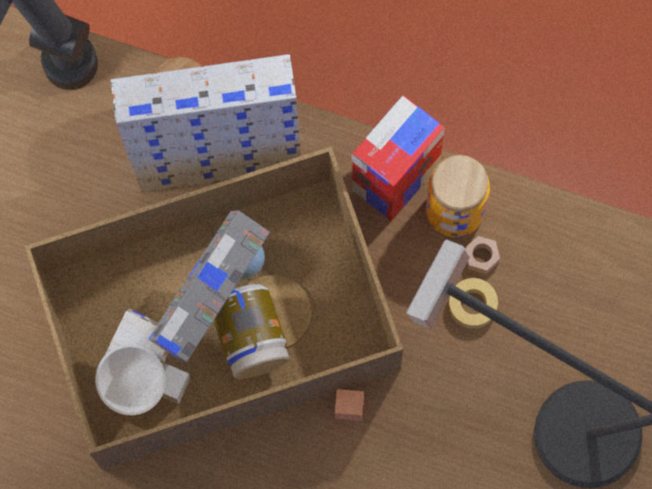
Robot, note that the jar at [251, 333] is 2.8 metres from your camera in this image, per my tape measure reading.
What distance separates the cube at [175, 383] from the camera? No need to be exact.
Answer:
2.8 metres
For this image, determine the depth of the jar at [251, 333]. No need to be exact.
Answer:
2.8 metres
